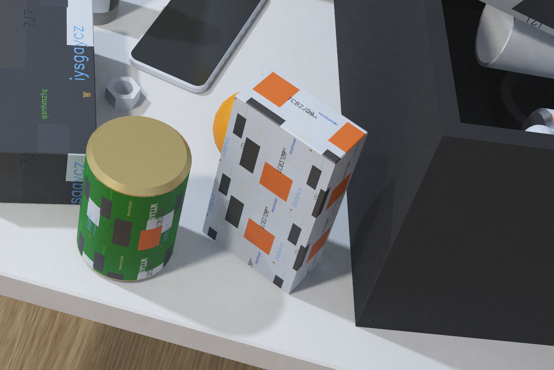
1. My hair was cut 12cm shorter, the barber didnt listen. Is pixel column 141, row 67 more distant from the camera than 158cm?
nope
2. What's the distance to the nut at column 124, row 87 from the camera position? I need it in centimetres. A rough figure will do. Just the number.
98
